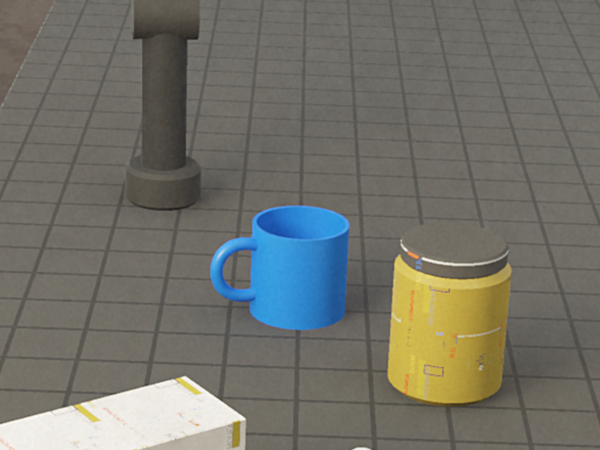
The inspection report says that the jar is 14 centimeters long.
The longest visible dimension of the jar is 14 centimeters.
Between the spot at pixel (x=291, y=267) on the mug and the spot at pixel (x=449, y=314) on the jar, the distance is 18 centimeters.
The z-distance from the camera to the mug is 154 centimeters.
